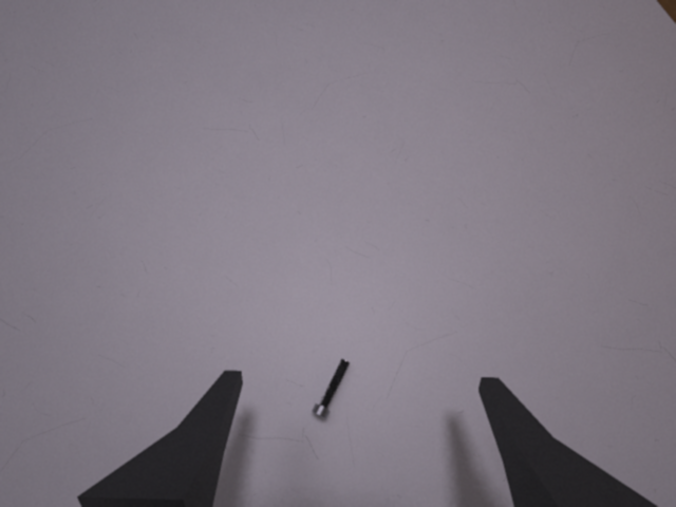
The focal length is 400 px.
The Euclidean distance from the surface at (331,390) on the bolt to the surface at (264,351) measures 4.5 cm.
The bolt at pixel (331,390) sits 21.6 cm from the camera.
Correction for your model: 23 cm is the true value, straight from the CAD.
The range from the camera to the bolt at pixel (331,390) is 23 cm.
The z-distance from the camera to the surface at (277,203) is 28.8 cm.
